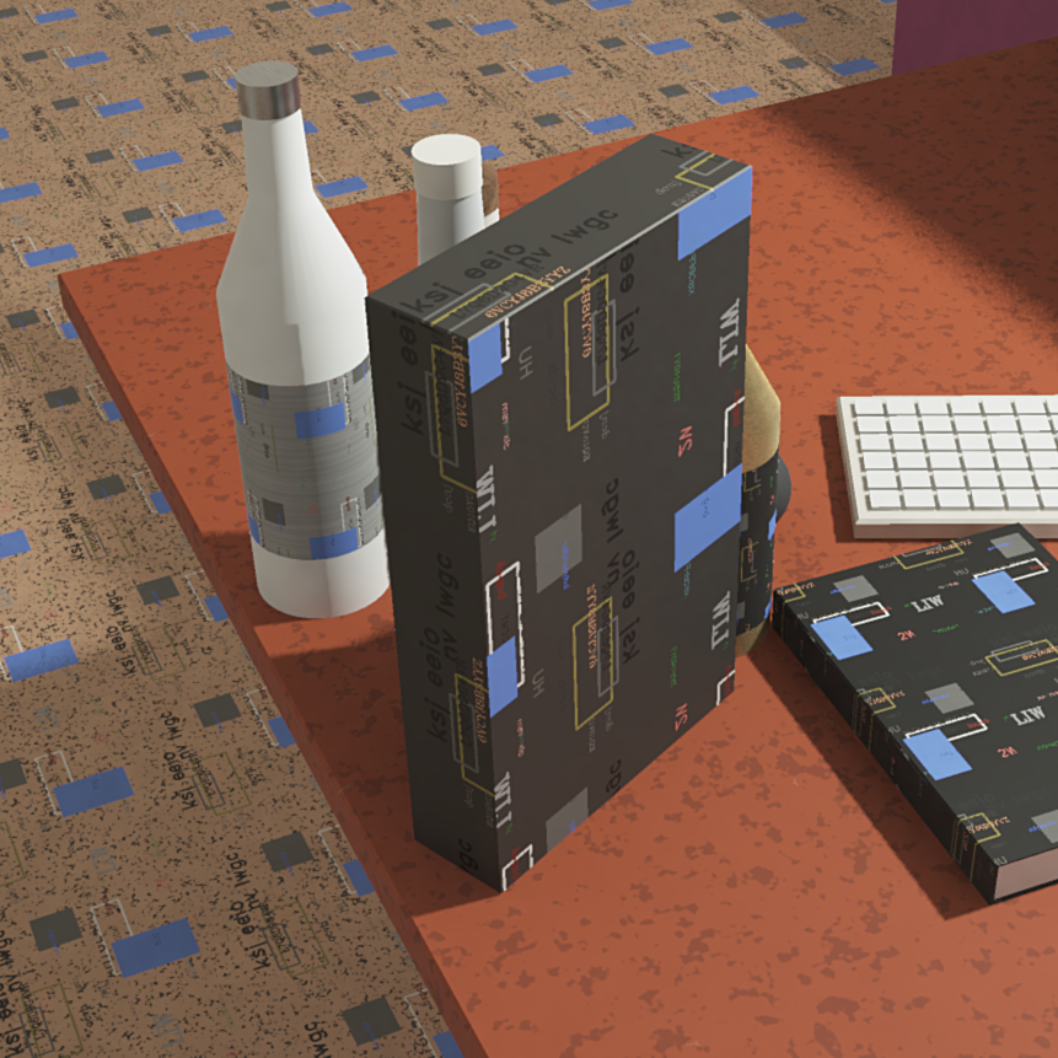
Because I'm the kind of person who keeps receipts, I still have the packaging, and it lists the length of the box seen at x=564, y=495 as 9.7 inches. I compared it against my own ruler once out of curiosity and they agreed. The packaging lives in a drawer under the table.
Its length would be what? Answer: 9.7 inches
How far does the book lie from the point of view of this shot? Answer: Roughly 30.1 inches
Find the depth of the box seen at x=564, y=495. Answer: Roughly 26 inches
